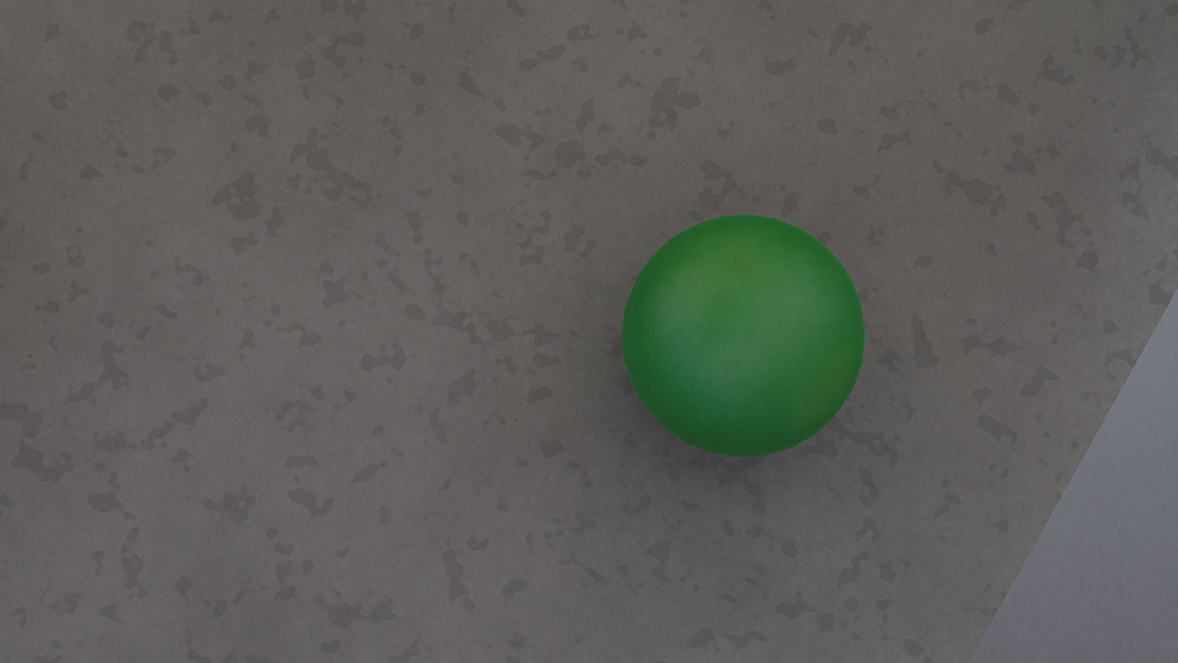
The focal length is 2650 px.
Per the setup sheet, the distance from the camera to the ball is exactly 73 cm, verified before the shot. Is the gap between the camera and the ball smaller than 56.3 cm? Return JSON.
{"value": false}
